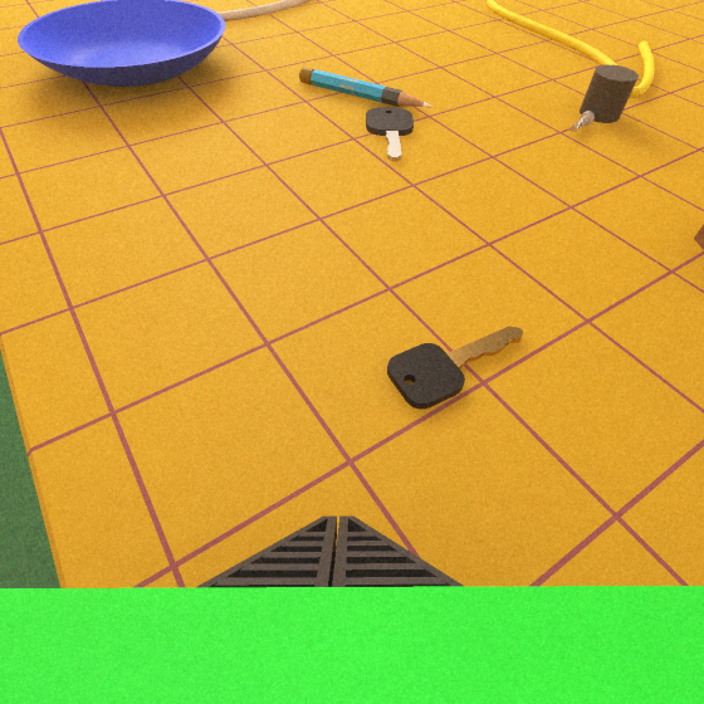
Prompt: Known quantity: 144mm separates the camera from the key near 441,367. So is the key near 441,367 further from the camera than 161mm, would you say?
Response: Nope.

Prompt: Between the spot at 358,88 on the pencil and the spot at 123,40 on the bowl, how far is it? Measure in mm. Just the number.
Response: 160

